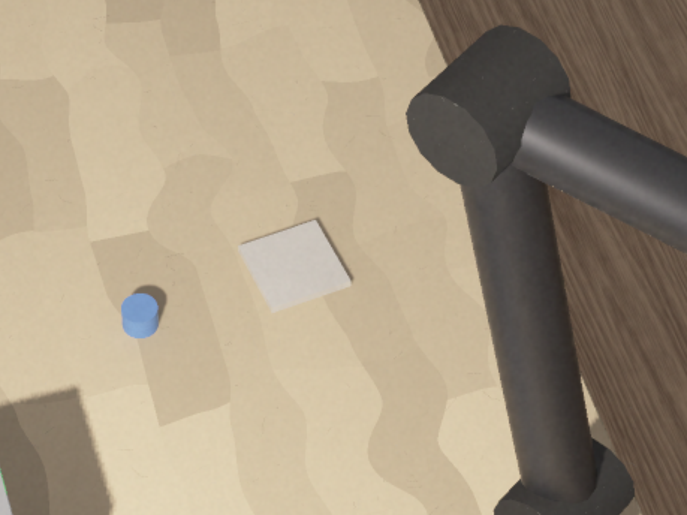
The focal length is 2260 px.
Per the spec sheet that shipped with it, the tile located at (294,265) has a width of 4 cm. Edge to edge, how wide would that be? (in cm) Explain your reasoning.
Physical size = 4.0 cm, as given
No estimate is needed, so the answer is 4.0 cm.
